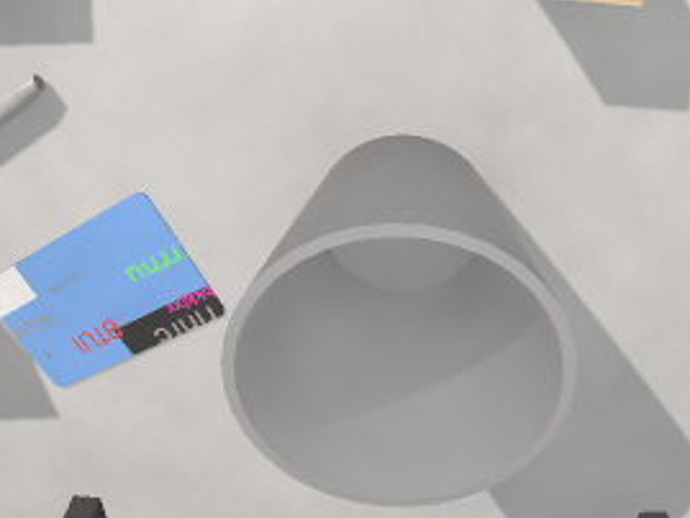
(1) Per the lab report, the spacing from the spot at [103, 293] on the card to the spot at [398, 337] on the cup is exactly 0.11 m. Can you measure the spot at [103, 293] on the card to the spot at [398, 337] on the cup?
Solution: Straight line: 0.11 m.
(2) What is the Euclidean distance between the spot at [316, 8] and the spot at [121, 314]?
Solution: It comes to 0.131 m.
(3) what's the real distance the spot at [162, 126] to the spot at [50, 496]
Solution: Straight line: 0.195 m.
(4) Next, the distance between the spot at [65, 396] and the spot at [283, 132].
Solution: Straight line: 0.148 m.
